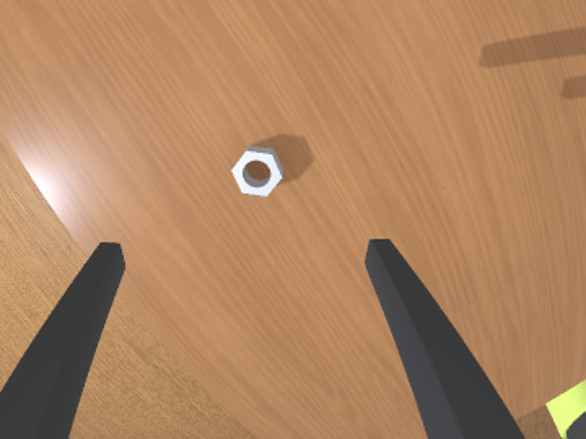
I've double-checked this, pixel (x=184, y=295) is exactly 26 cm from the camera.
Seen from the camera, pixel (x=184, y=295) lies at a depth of 26 cm.
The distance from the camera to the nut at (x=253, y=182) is 21.2 cm.
